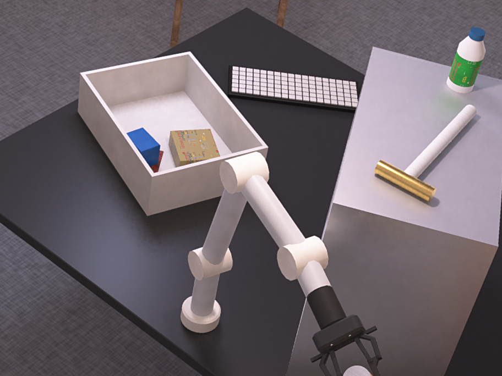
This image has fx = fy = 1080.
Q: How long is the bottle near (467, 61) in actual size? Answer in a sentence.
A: I'd say 0.14 meters.
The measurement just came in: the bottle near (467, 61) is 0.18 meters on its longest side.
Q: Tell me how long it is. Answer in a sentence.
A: That's given as 0.18 meters.
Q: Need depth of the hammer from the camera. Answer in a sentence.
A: It's 2.57 meters away.
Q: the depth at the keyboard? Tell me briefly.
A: 3.84 meters.
